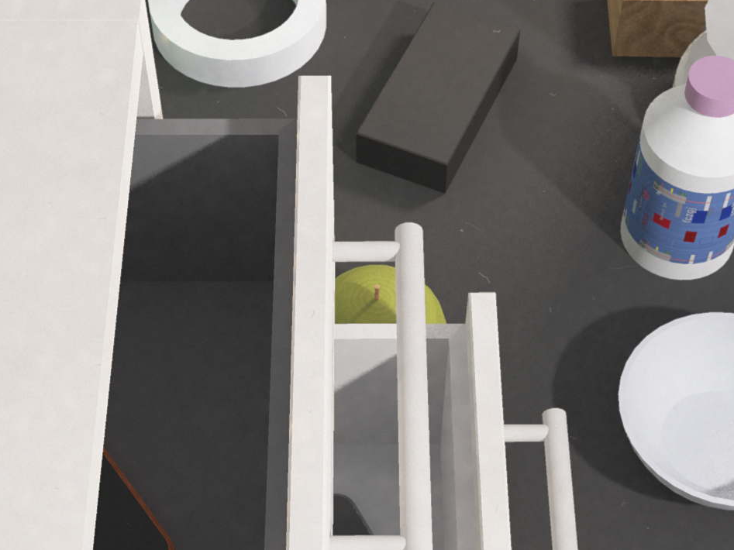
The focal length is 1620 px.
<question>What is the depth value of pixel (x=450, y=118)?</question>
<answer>92.9cm, roughly.</answer>
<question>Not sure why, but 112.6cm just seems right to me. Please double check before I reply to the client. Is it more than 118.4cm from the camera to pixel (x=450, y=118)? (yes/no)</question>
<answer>No.</answer>
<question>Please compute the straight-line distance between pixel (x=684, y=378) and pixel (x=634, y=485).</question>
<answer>About 6.5cm, straight-line.</answer>
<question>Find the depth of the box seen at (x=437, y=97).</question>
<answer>Depth: 93.8cm.</answer>
